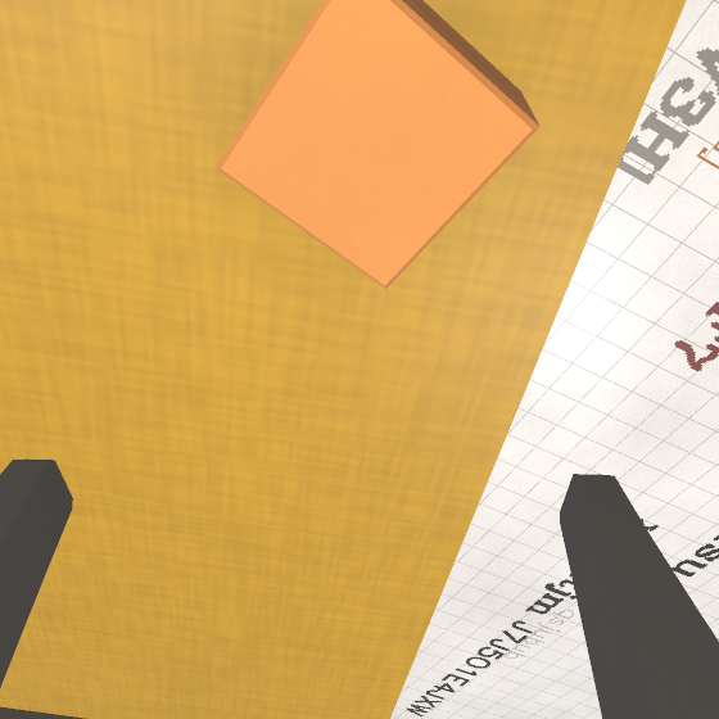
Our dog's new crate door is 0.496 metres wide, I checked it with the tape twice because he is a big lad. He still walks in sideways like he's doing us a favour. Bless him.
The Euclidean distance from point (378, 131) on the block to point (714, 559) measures 0.199 metres.
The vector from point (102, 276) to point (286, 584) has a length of 0.143 metres.
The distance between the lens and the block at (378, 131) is 0.115 metres.
